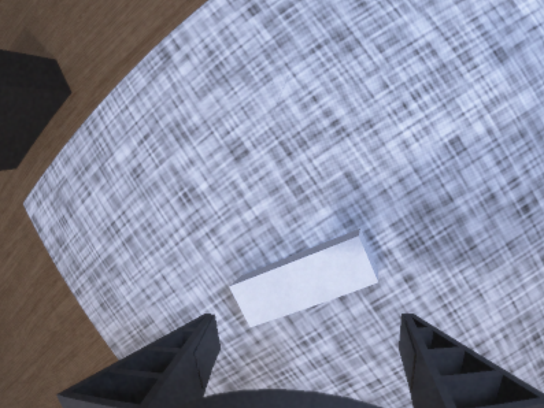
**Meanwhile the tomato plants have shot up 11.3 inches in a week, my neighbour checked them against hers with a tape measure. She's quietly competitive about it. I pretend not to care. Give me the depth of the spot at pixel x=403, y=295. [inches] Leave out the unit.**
10.4

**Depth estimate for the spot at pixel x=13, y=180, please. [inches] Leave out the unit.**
63.7

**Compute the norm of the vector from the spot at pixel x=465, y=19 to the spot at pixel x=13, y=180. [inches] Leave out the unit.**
78.7

